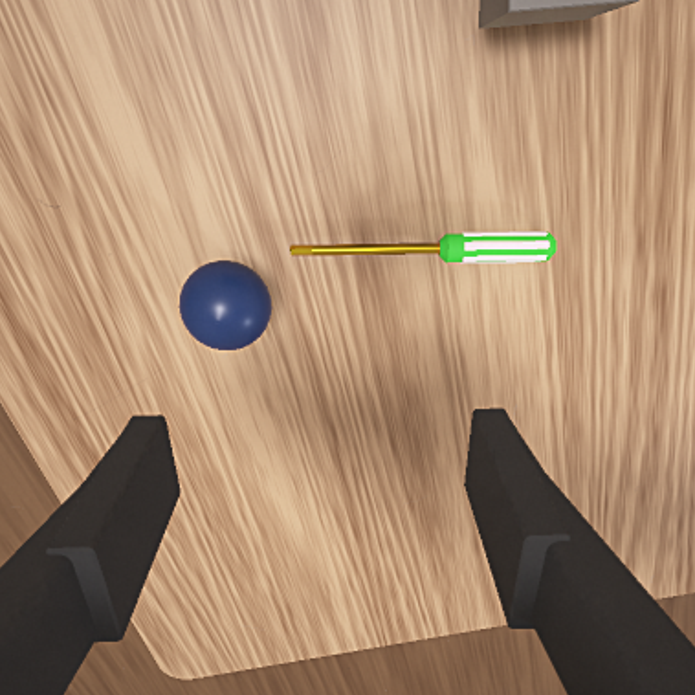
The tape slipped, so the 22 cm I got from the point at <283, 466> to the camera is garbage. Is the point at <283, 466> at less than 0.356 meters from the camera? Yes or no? yes
